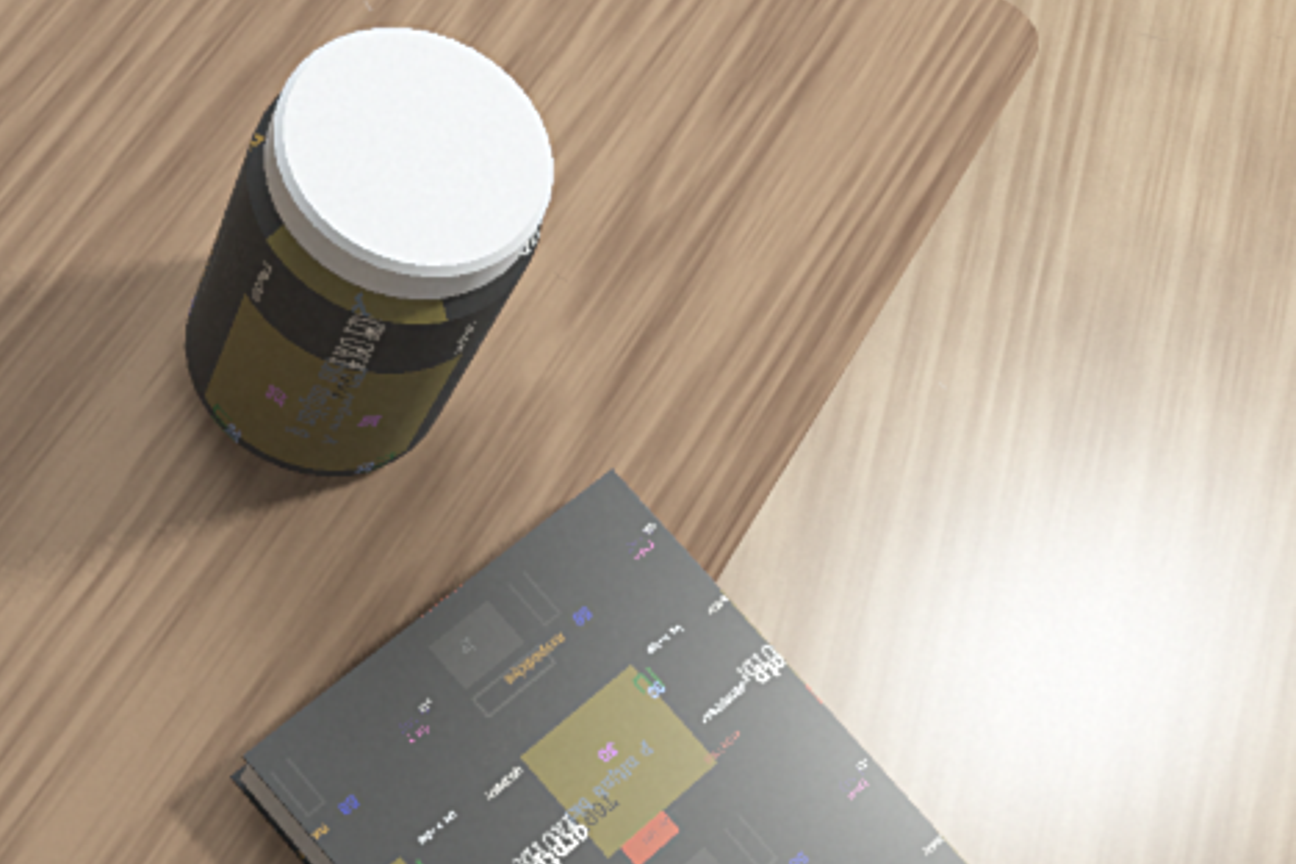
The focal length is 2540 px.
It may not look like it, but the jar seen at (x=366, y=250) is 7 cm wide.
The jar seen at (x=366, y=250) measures 7 cm across.
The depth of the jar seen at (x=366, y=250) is 57 cm.
